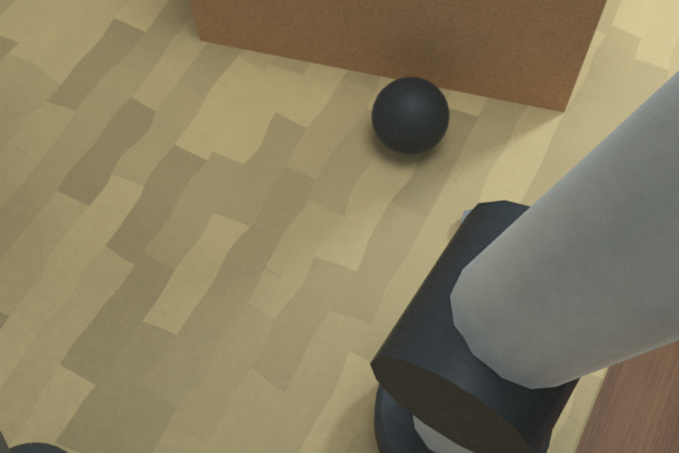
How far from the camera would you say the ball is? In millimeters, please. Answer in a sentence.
The ball has a depth from the camera of 594 mm.

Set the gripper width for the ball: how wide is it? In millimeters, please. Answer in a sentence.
In reality, the ball is 56 mm wide.

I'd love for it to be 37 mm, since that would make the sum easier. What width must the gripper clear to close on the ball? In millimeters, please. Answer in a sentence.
Width-wise, the ball comes in at 56 mm.

